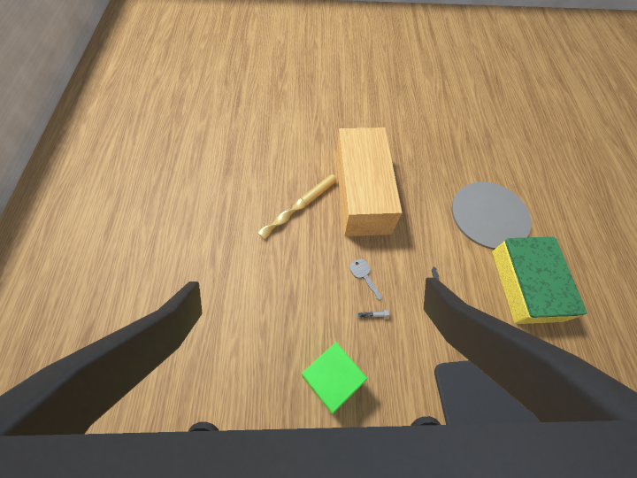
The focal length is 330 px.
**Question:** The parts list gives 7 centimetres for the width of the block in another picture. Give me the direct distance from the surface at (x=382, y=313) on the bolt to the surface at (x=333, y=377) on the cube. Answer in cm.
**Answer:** 9

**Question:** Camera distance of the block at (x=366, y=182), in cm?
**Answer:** 37

